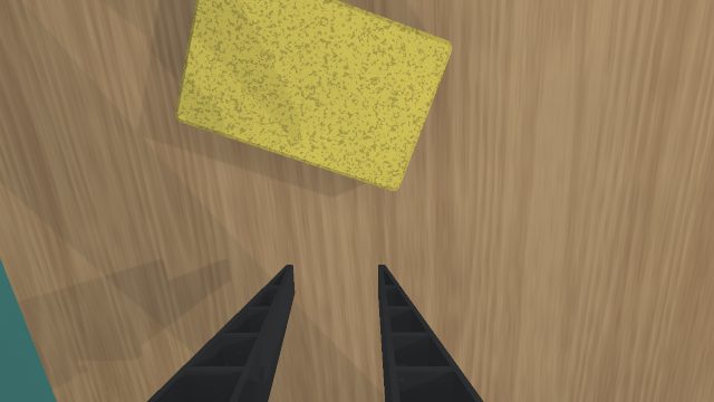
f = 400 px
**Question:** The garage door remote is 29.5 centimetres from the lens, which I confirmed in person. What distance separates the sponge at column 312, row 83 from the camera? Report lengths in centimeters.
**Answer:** 18.5

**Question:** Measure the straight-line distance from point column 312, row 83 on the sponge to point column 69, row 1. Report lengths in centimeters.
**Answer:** 14.3

